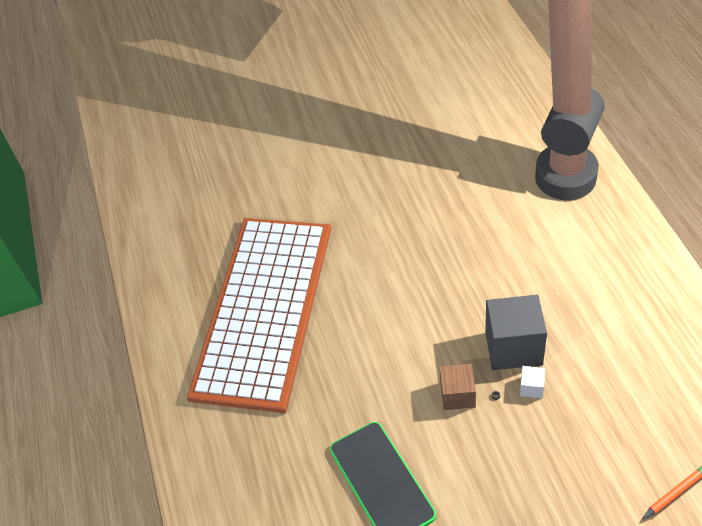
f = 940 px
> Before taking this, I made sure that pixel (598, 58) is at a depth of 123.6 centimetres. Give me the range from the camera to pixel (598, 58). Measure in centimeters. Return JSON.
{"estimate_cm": 123.6}
